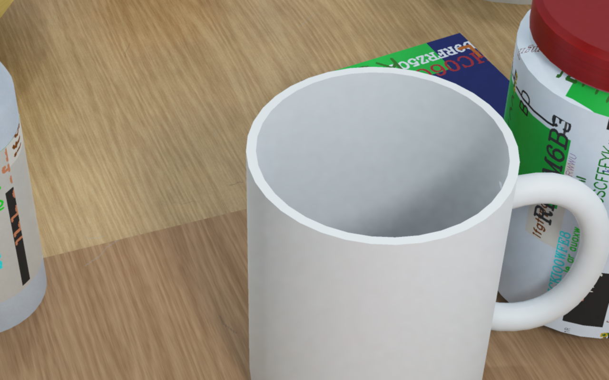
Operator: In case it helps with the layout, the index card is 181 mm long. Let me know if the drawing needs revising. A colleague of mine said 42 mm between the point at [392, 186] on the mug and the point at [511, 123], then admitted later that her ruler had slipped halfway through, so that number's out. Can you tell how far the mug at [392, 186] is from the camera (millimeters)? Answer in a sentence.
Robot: The mug at [392, 186] has a depth from the camera of 456 mm.
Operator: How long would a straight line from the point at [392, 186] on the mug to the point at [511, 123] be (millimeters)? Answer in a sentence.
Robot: The 3D distance between the point at [392, 186] on the mug and the point at [511, 123] comes to 48 mm.
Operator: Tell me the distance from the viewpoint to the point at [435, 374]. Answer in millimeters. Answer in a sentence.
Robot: The distance between the lens and the point at [435, 374] is 409 mm.
